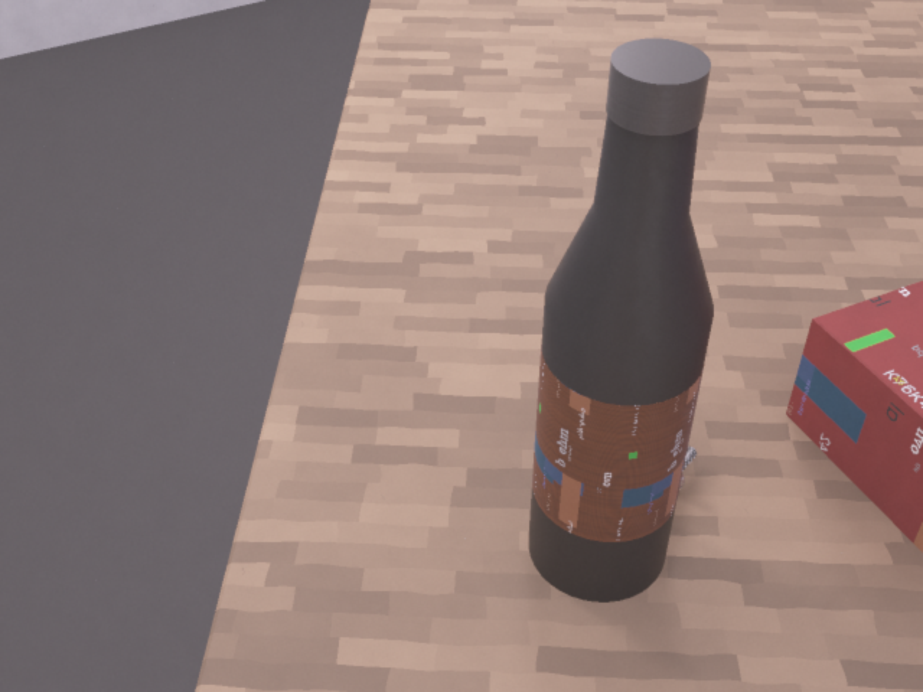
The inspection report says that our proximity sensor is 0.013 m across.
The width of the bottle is 0.057 m.
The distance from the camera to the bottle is 0.37 m.
